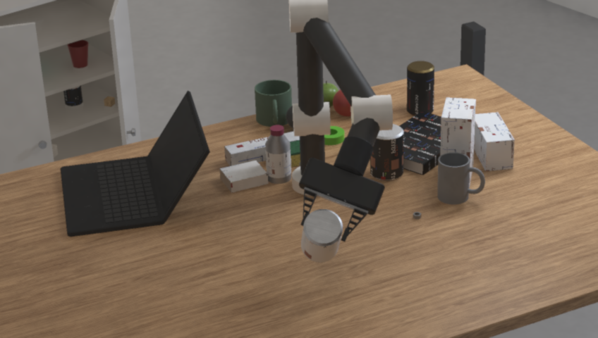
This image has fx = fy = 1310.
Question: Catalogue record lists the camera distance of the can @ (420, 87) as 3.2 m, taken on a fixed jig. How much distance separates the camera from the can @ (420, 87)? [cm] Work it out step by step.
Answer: Distance ≈ 320.0 cm (as stated)
Answer: 320.0 cm
